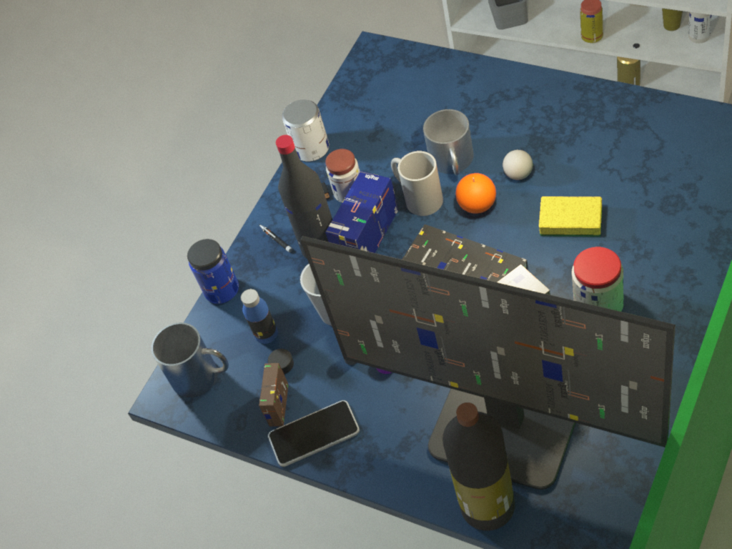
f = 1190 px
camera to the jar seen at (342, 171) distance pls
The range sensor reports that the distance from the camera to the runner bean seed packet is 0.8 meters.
The jar seen at (342, 171) sits about 2.24 meters away.

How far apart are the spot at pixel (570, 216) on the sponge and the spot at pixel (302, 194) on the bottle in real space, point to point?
Roughly 0.49 meters in a straight line.

